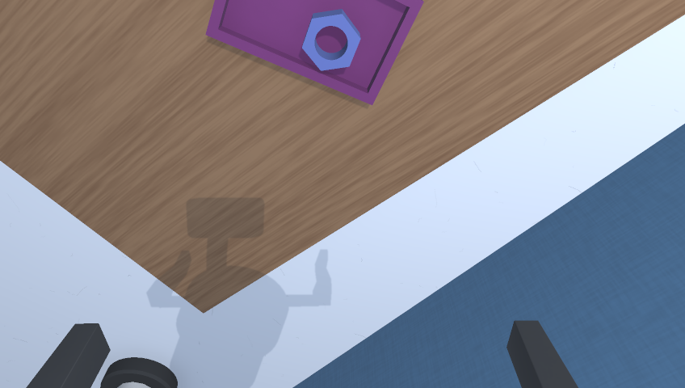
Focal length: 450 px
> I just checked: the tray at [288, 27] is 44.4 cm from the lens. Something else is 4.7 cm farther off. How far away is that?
49.1 cm
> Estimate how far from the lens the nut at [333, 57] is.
44.2 cm
